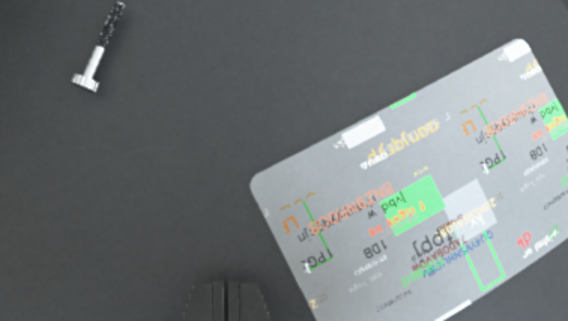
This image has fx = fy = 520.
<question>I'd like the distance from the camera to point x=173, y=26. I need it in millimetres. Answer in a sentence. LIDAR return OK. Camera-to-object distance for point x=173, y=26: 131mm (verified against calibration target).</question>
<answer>You said it's 131mm.</answer>
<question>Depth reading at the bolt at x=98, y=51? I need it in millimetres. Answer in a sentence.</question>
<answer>That's 124mm.</answer>
